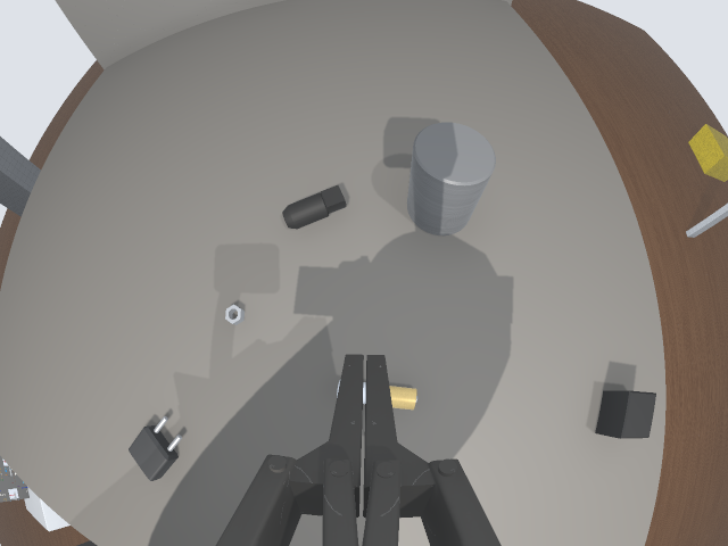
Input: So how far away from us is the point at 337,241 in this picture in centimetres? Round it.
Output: 23 cm.
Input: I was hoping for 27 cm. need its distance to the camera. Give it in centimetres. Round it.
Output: 23 cm.
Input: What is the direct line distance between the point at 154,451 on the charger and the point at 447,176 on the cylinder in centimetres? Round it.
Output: 28 cm.
